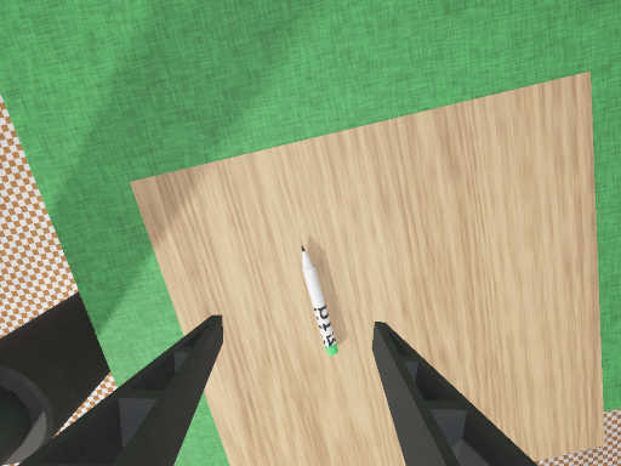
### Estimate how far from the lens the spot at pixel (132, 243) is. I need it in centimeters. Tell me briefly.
24 centimeters from the camera.

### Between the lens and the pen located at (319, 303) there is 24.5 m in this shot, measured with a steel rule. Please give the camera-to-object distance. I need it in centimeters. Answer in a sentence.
About 24.5 centimeters, going by the photo. Is 24.5 m a typo?

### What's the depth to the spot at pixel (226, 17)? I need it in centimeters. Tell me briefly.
21.1 centimeters from the camera.

